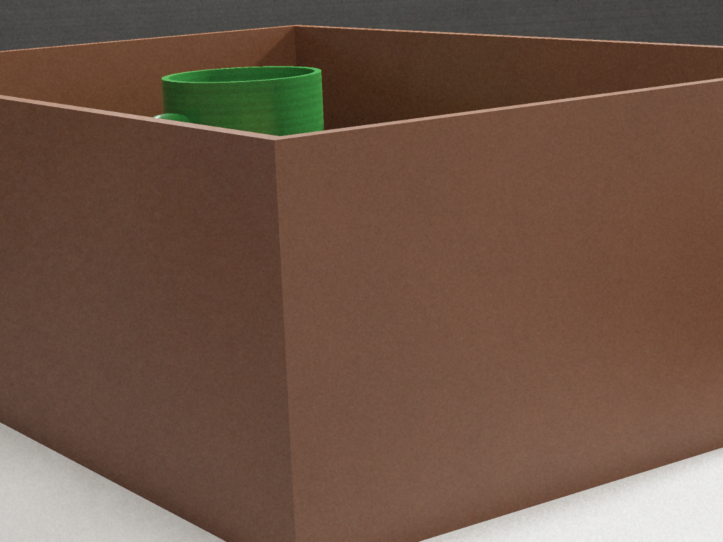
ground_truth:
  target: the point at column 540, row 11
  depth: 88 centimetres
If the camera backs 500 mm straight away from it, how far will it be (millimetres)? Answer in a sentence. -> That would be 1380 mm.
